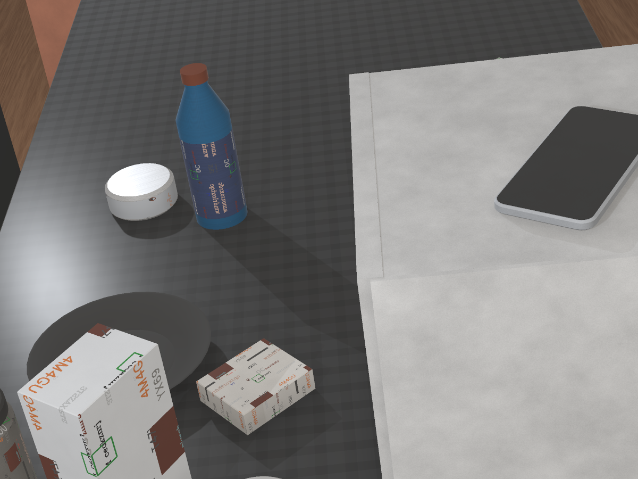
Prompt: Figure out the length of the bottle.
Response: Approx. 19.9cm

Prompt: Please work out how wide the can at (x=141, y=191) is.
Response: Approx. 8.3cm

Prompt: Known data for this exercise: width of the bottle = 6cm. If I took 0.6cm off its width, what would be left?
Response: 5.4cm

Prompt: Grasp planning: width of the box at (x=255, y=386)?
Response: Approx. 9cm

